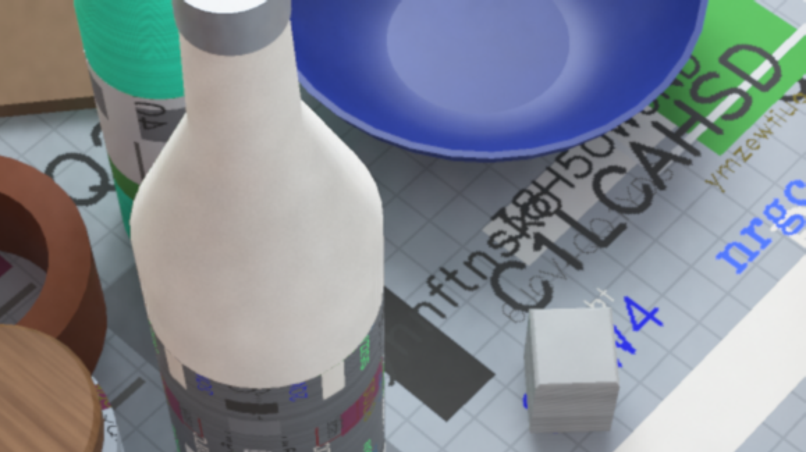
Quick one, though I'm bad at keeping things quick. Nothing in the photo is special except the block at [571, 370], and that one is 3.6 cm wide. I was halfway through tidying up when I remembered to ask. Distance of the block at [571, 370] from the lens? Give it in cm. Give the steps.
Real size = 3.6 cm (given)
Edge pixels: (525, 371), (617, 368)
Size in pixels = √((617 − 525)² + (371 − 368)²) = 92 px
Focal length ≈ 1880 px
Distance = focal length × real size ÷ size in pixels = 1880 × 3.6 ÷ 92 = 73.6 cm
